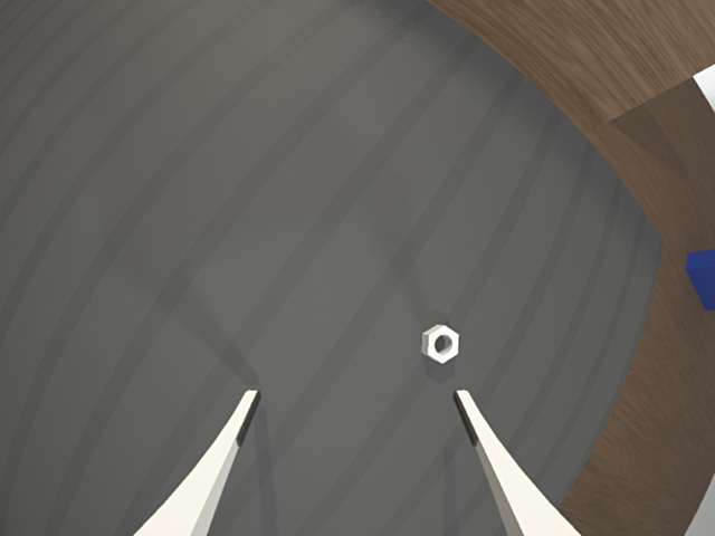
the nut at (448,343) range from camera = 6.5 inches
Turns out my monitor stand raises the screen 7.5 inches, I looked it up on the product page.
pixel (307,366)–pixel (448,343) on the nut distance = 2.8 inches
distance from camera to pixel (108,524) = 4.7 inches
